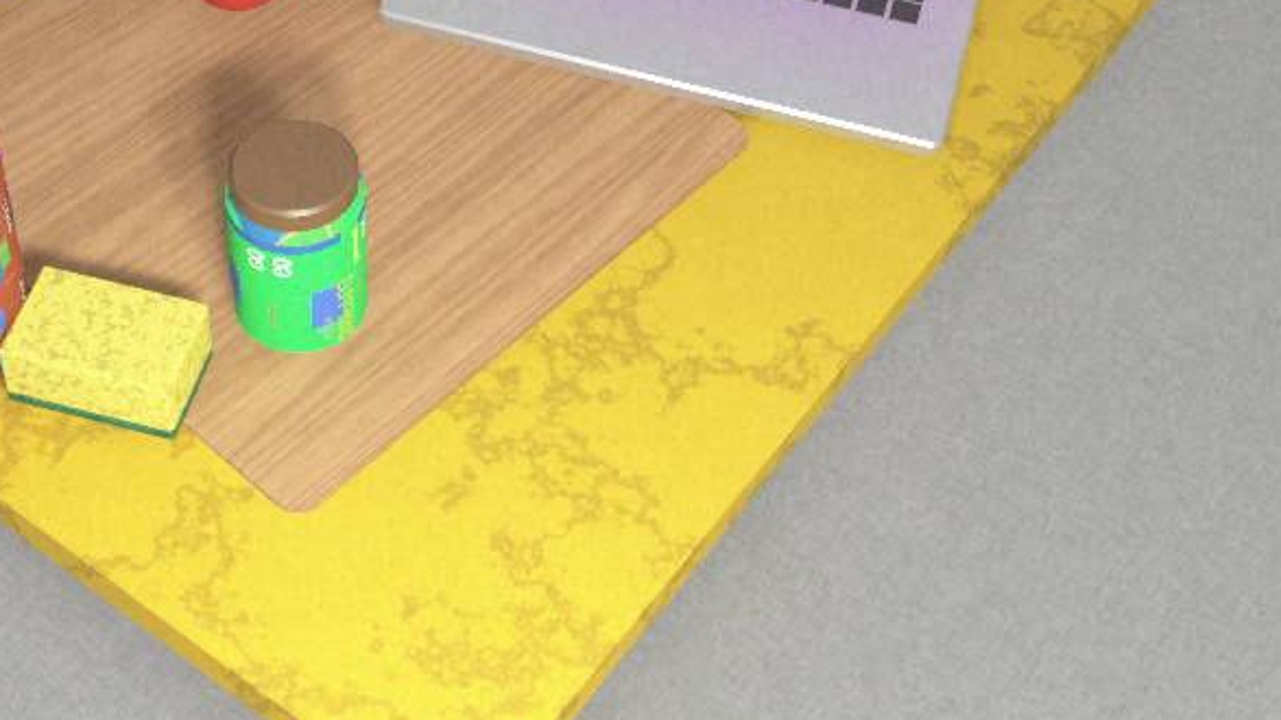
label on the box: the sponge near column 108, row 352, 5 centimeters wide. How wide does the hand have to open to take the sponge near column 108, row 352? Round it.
5 centimeters wide.

